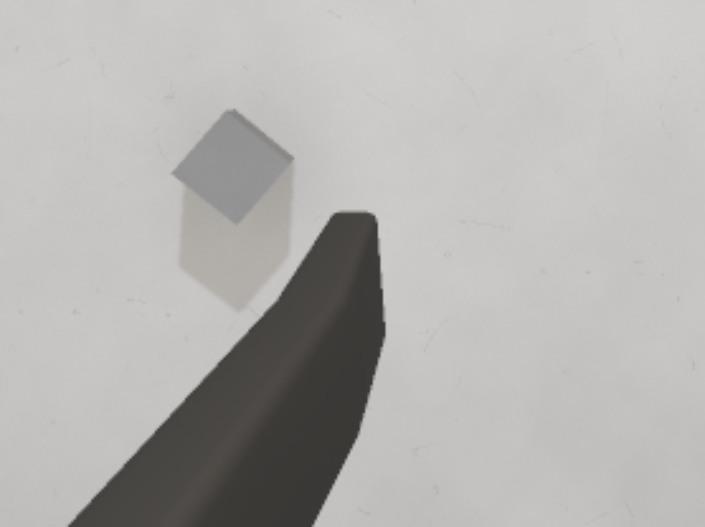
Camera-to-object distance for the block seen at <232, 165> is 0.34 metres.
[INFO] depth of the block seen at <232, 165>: 0.34 metres
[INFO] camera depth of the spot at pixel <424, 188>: 0.374 metres
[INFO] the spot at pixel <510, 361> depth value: 0.39 metres
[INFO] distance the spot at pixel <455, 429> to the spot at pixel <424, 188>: 0.11 metres
